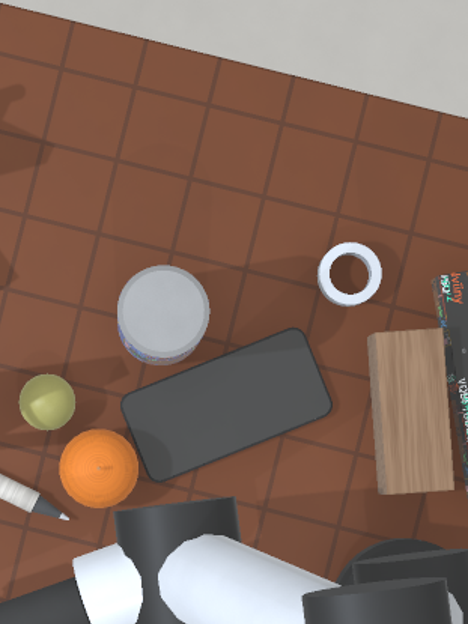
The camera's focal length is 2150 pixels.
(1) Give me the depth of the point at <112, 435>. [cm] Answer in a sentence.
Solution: Along the camera's viewing axis, the point at <112, 435> is 160 cm out.
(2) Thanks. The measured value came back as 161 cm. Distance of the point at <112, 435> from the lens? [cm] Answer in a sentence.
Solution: Measured from the camera, the point at <112, 435> is 161 cm away.
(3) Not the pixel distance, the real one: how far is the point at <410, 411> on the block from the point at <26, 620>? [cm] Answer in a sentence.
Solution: Taking depth into account, the point at <410, 411> on the block and the point at <26, 620> are 33 cm apart.
